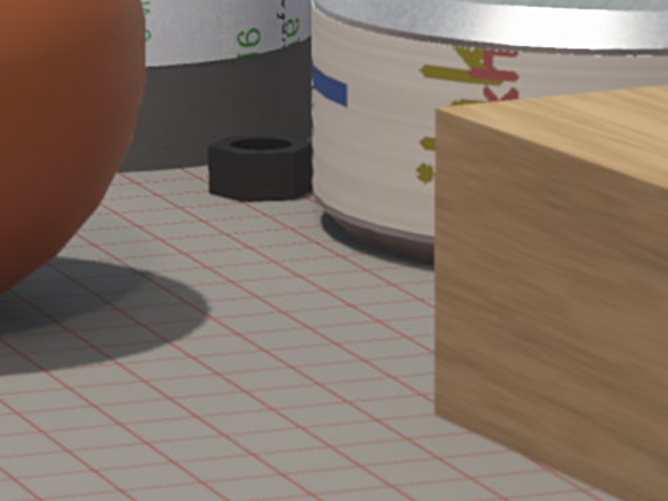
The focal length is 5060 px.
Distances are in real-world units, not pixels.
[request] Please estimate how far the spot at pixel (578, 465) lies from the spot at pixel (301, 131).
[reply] Just about 194 millimetres.
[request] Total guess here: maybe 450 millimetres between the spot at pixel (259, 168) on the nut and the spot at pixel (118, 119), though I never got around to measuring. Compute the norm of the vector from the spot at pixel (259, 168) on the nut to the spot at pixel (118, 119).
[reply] Looks like 87 millimetres.
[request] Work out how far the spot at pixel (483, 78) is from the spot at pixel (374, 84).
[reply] It comes to 18 millimetres.
